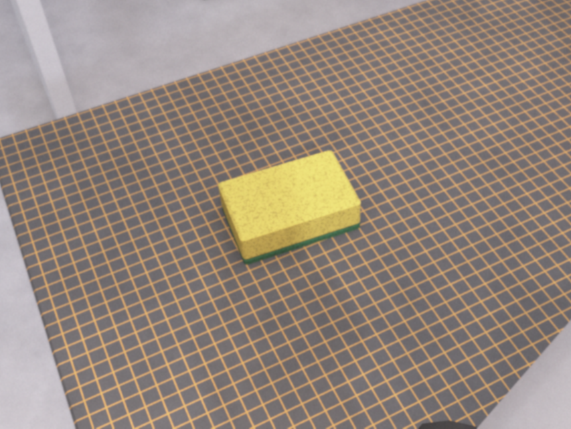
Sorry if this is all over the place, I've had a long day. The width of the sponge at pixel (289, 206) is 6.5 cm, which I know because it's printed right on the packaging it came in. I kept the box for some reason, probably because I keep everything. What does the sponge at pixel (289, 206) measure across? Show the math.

Actual span ≈ 6.5 cm (your figure)
Answer: 6.5 cm
